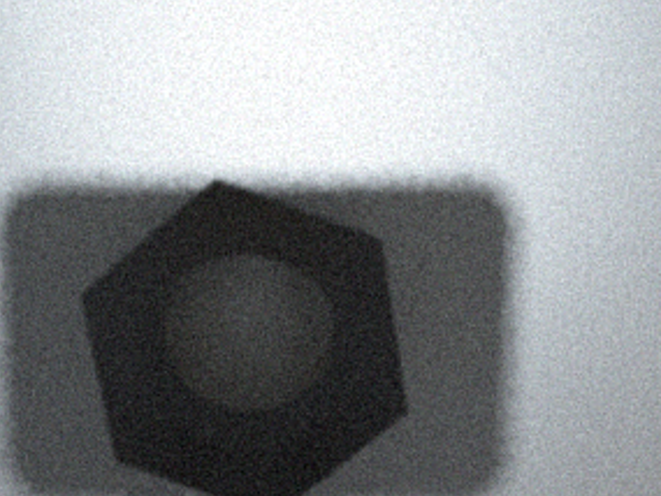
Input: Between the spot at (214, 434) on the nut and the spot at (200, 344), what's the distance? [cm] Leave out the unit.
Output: 1.9
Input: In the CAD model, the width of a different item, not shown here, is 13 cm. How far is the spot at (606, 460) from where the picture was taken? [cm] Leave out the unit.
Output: 14.7
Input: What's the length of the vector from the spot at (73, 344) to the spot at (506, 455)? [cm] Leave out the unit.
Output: 6.7
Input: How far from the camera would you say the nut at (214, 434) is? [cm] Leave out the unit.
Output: 12.7
